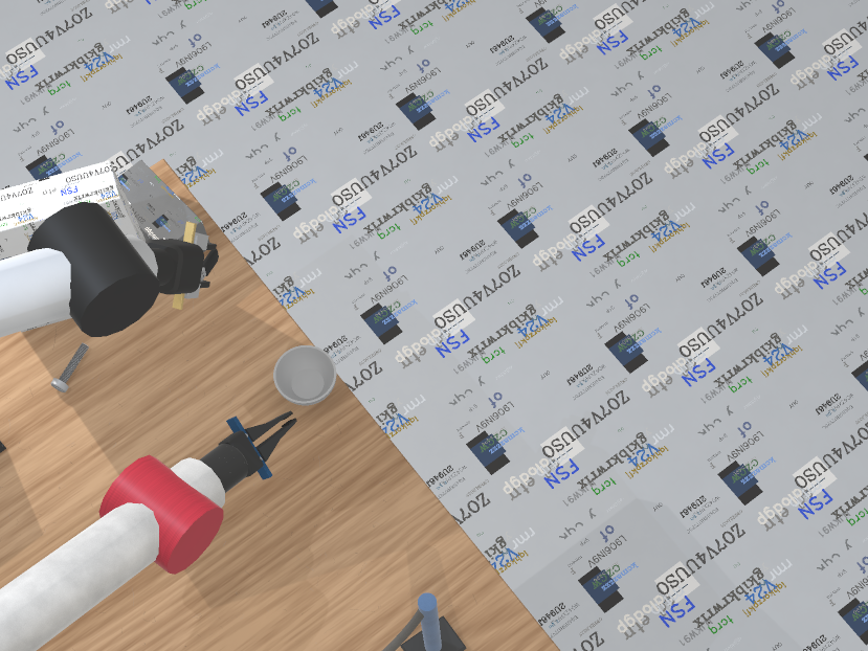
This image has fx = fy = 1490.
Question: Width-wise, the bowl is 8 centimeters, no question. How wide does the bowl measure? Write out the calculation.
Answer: Physical size = 8.0 cm (as stated)
Answer: 8.0 cm
